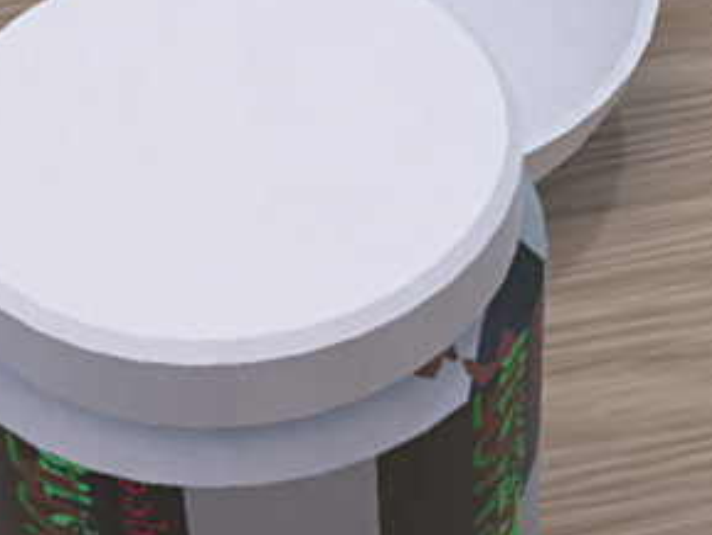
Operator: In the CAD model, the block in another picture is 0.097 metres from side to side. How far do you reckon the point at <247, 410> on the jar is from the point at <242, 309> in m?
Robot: Roughly 0.012 metres in a straight line.
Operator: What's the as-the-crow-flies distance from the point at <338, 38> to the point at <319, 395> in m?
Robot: Close to 0.053 metres.
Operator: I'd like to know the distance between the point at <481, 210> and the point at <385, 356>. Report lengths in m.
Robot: Looks like 0.021 metres.
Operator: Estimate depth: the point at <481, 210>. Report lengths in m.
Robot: I'd estimate 0.292 metres.
